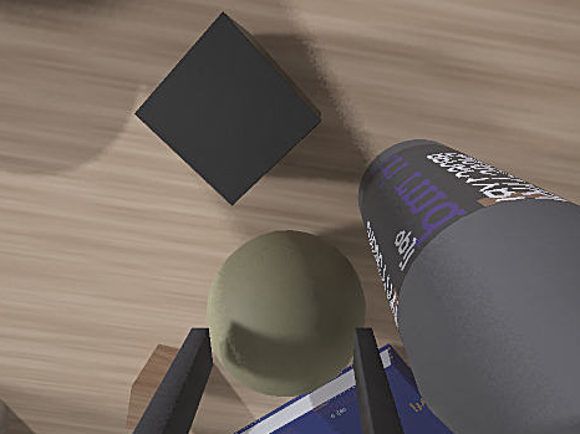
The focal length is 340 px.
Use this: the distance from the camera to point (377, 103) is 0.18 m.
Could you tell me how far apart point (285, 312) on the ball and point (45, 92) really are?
Roughly 0.178 m
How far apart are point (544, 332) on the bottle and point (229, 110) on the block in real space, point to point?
Roughly 0.122 m
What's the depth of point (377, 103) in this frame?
0.18 m
